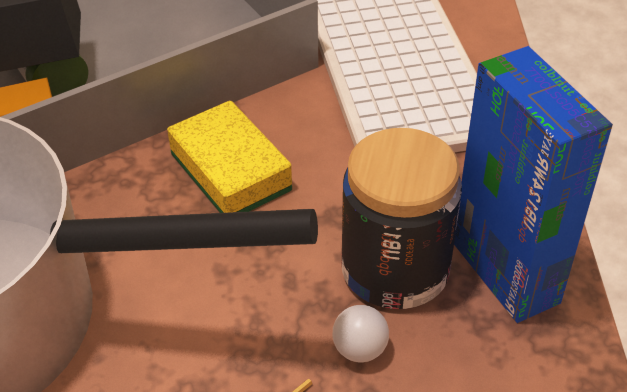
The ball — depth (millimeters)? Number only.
658

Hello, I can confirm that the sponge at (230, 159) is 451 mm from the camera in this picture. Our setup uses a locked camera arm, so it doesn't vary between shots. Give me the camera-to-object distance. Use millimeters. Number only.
451

